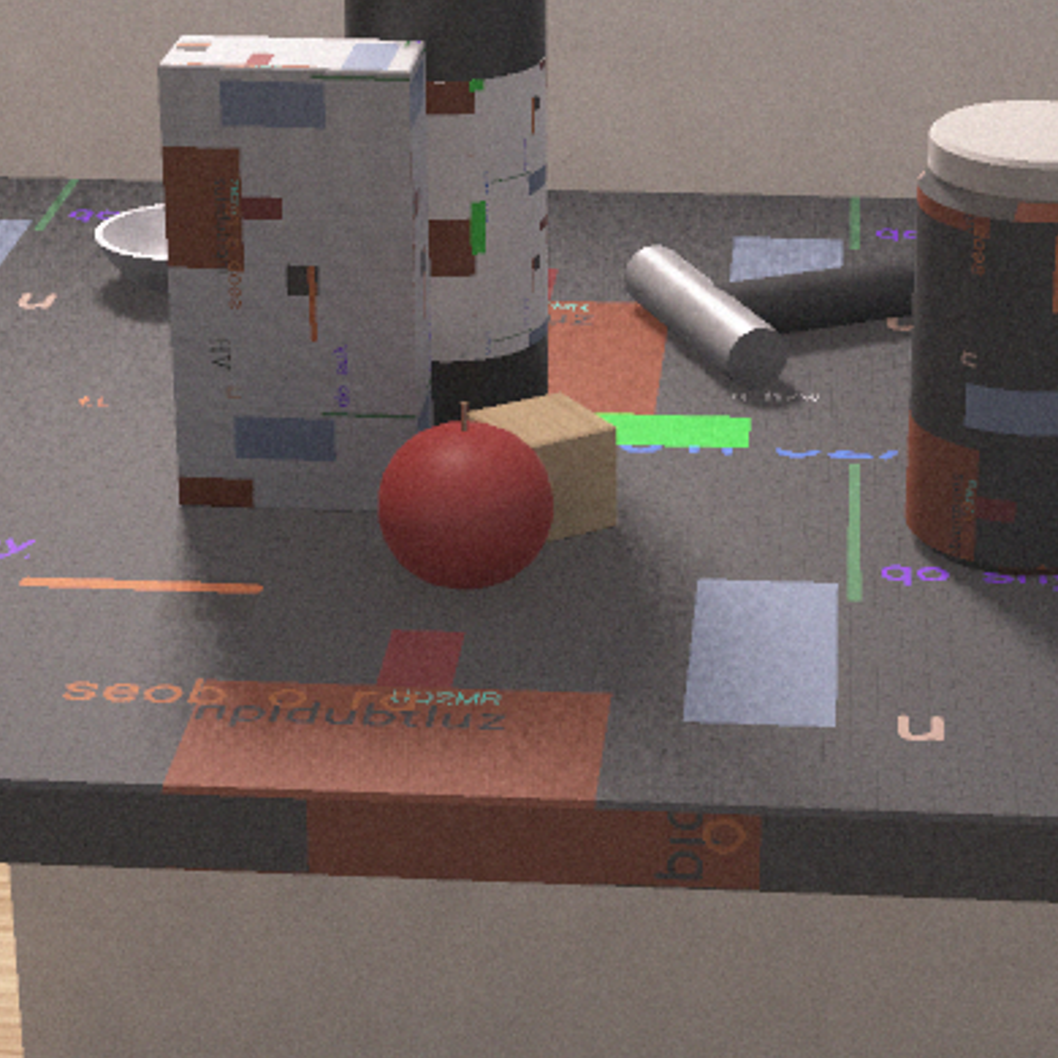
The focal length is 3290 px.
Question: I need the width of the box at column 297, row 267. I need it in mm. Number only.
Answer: 93

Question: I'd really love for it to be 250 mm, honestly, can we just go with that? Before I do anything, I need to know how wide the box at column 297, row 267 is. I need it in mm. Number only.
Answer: 93

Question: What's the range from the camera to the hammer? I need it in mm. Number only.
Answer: 1385

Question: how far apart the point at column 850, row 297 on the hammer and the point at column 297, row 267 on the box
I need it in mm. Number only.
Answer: 296

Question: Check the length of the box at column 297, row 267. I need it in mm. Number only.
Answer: 174

